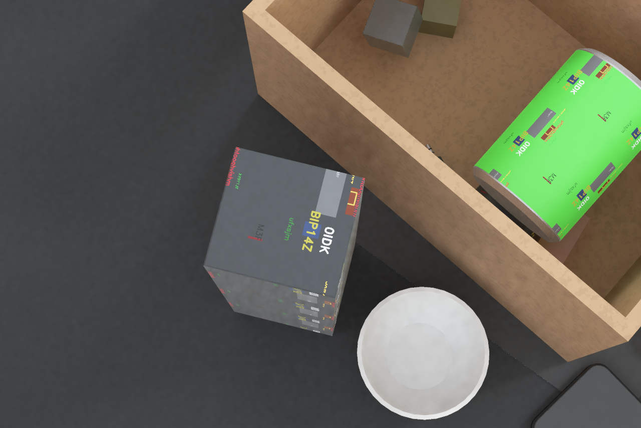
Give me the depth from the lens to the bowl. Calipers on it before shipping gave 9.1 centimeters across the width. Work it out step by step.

Actual size = 9.1 cm (from the question)
Edges: (376, 306), (470, 400)
Size in the image = √((470 − 376)² + (400 − 306)²) = 133 px
Focal length ≈ 1170 px
Distance from the camera = focal length × actual size ÷ size in the image = 1170 × 9.1 ÷ 133 = 80.1 cm
